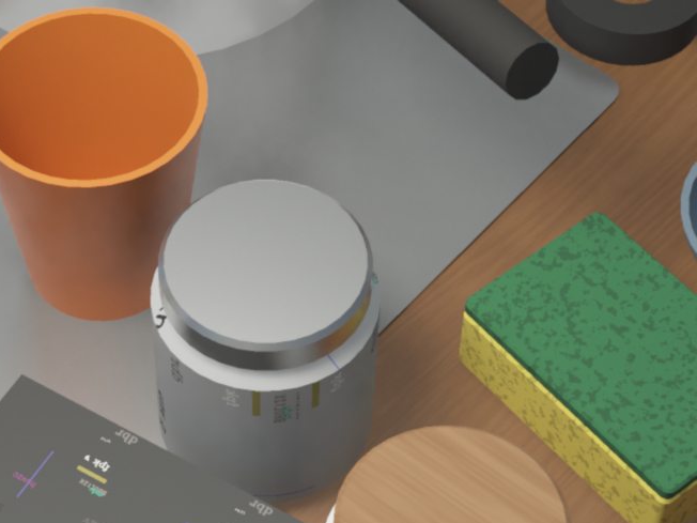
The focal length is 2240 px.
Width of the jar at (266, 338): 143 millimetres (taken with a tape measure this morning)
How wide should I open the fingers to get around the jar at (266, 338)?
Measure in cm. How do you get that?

True span = 14.3 cm (as stated)
So the width is 14.3 cm.
